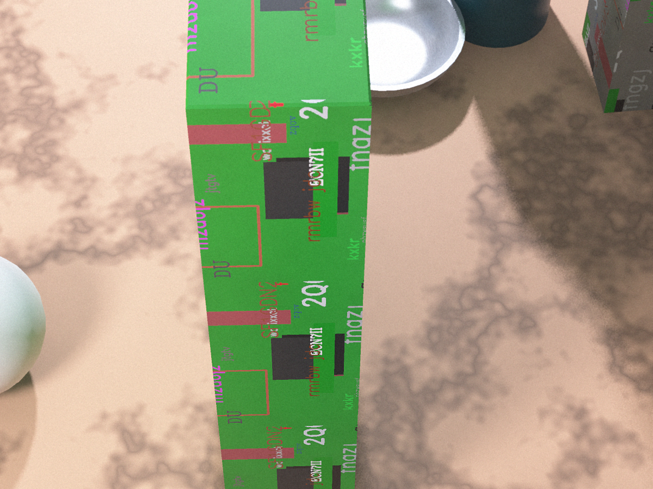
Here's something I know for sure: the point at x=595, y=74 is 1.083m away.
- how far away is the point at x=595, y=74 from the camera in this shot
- 1.083m
